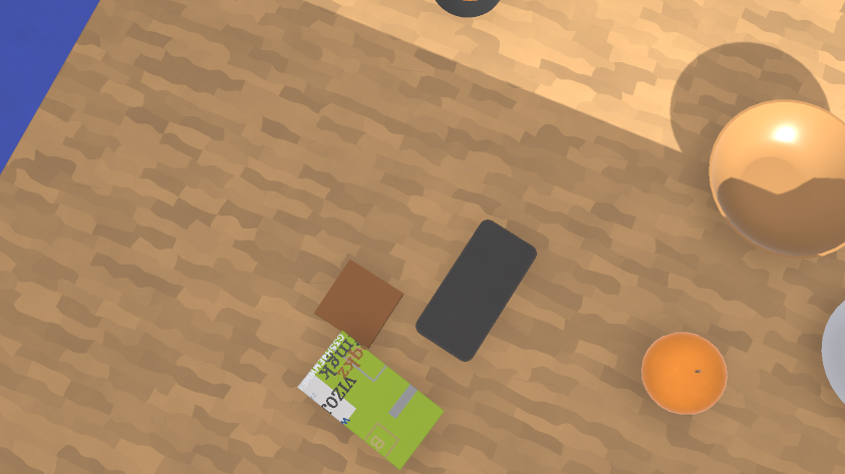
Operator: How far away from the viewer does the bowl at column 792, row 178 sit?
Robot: It's 87.9 cm away.
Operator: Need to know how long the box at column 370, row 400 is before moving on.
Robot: I make the box at column 370, row 400 about 12.8 cm.
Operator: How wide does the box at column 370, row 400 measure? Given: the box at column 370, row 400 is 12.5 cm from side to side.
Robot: The stated value is 12.5 cm.
